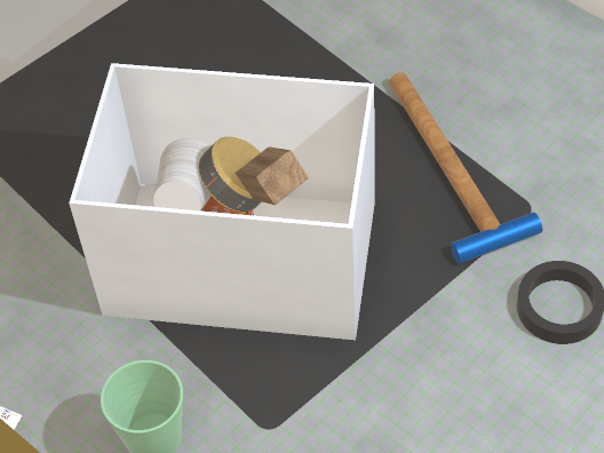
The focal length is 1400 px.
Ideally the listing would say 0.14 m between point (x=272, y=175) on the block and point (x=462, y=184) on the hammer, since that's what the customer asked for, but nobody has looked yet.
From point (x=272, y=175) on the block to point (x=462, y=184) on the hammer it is 0.31 m.
